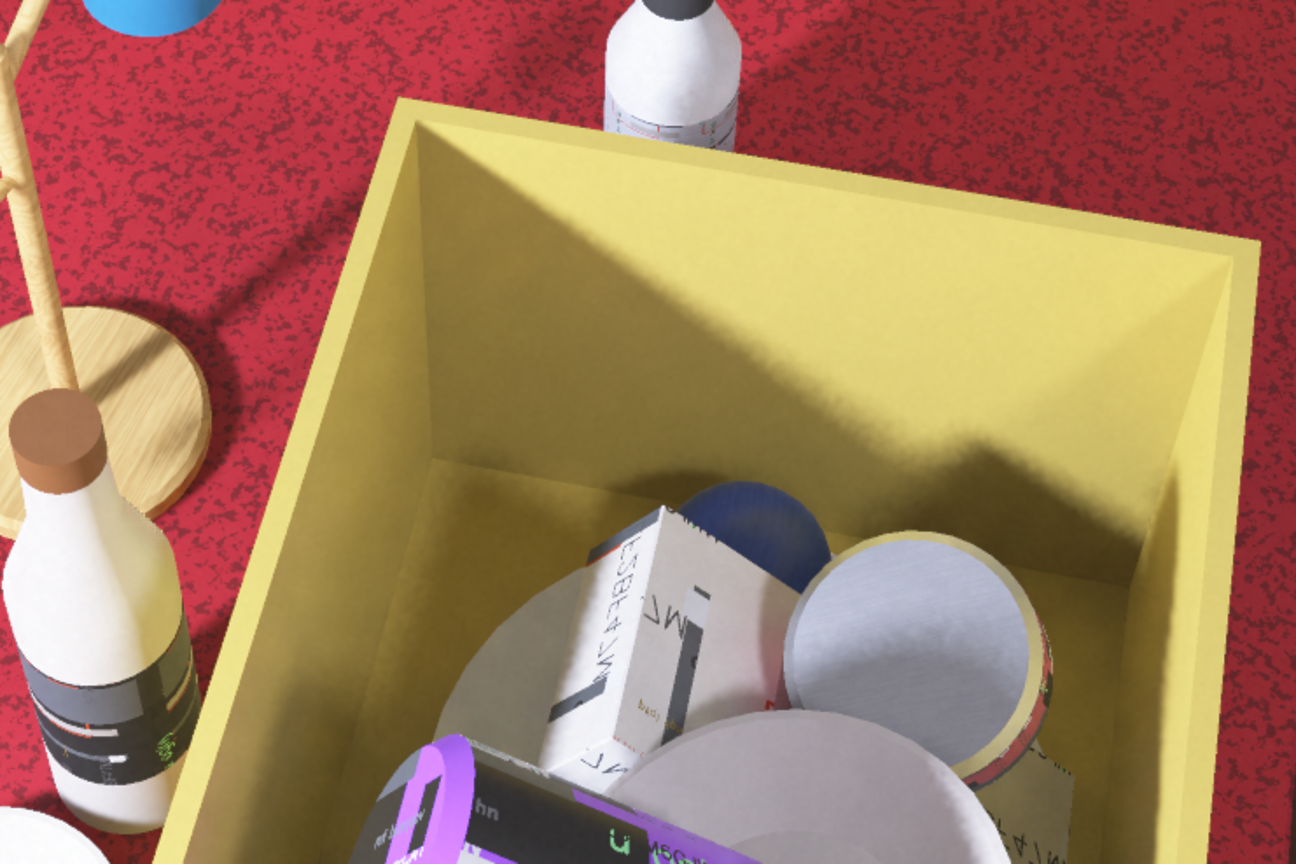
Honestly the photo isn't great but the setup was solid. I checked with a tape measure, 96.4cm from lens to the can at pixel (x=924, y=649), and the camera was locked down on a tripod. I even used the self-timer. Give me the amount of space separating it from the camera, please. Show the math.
Distance = 96.4 cm, as given
Answer: 96.4 cm
